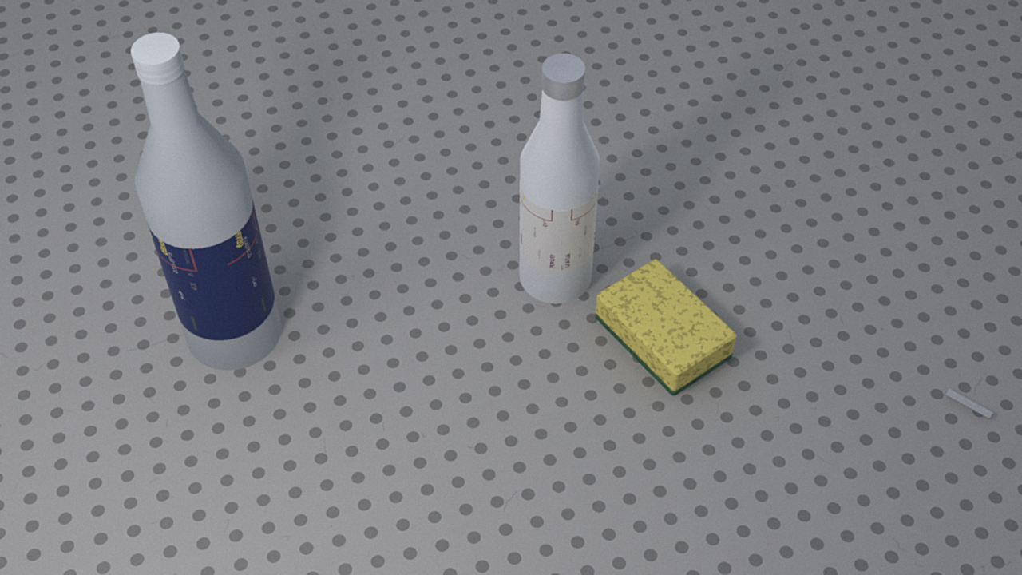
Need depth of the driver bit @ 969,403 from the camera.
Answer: 102.6 cm.
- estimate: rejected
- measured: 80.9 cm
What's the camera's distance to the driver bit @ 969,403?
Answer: 80.9 cm.
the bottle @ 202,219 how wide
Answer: 5.8 cm.
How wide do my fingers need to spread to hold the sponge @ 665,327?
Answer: 5.5 cm.
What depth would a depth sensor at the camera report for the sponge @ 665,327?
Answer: 81.9 cm.
